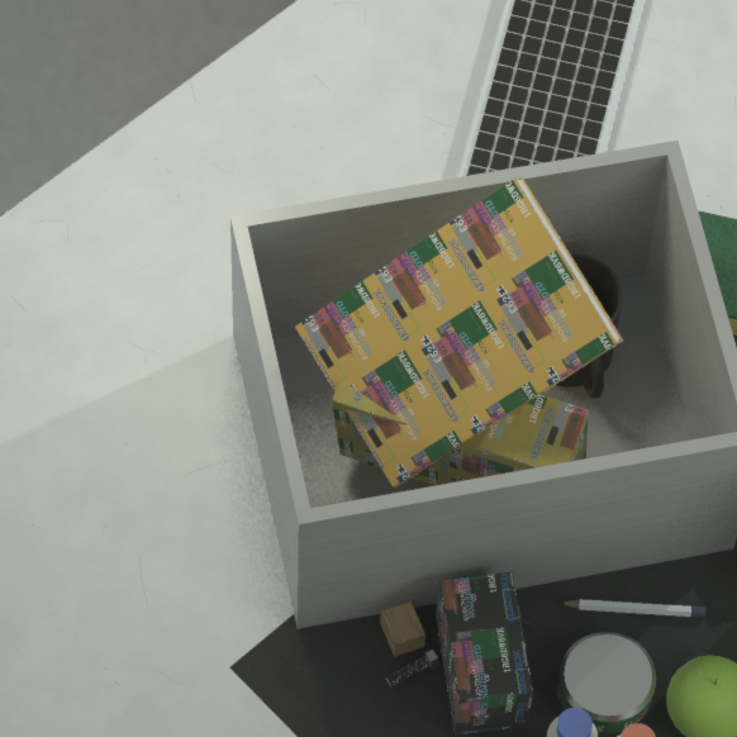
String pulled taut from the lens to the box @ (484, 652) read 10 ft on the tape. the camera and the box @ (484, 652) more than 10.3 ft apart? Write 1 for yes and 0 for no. 0
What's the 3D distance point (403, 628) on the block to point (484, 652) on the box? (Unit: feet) 0.3 ft
